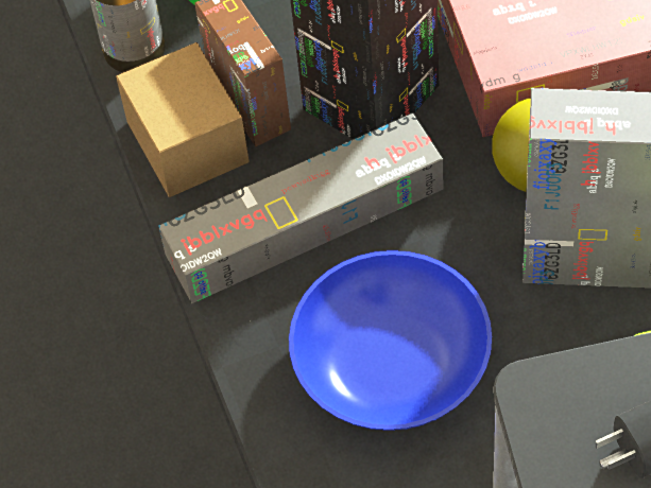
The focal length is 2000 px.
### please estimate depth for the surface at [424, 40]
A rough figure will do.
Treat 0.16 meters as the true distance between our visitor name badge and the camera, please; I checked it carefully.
1.4 meters

